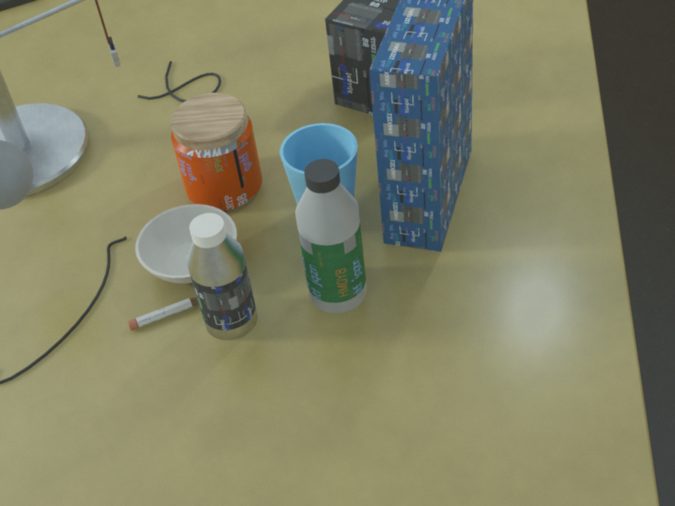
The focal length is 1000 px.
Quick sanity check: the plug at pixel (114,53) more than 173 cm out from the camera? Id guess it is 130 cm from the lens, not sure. no
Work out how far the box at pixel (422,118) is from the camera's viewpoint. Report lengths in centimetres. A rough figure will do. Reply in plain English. Approximately 88 cm.
